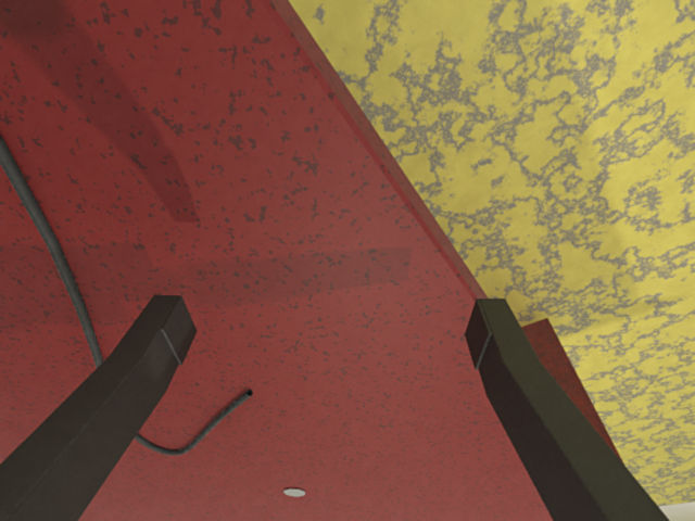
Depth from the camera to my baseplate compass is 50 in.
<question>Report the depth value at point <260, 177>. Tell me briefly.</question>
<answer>I'd estimate 5.5 in.</answer>
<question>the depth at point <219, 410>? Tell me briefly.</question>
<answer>It's 10.5 in away.</answer>
